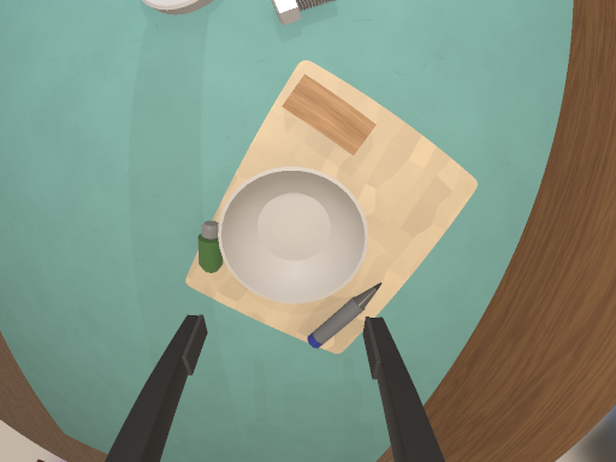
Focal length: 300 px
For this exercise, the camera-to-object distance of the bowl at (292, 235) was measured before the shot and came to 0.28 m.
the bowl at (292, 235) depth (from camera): 0.28 m.
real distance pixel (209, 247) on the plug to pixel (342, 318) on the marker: 0.152 m.
